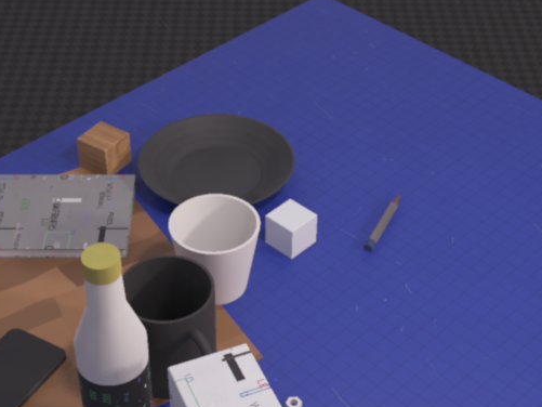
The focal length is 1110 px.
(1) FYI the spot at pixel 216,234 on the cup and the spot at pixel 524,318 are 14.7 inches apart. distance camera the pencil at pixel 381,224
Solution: 54.9 inches
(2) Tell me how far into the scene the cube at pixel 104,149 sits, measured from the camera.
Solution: 56.8 inches
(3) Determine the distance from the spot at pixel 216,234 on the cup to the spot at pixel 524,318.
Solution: 14.7 inches
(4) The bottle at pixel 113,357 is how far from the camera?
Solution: 39.9 inches
